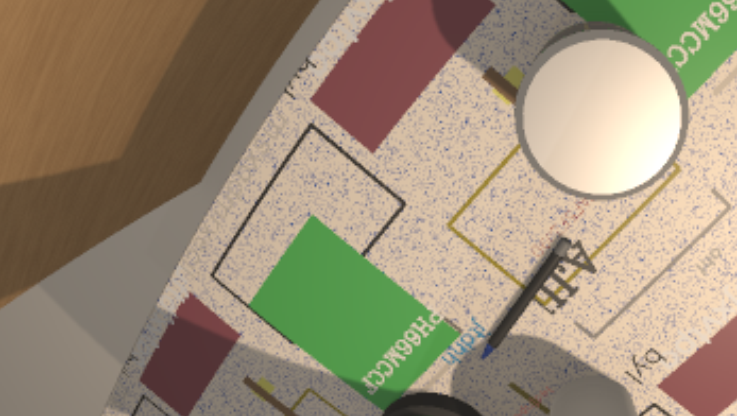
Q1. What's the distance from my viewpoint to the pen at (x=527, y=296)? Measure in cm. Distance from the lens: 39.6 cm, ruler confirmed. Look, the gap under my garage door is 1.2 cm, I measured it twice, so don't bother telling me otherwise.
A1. The answer is 39.6 cm.

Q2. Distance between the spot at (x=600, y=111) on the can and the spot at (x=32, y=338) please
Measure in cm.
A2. It comes to 163.7 cm.

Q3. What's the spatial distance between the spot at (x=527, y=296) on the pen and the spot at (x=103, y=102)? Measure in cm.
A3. Straight line: 50.3 cm.

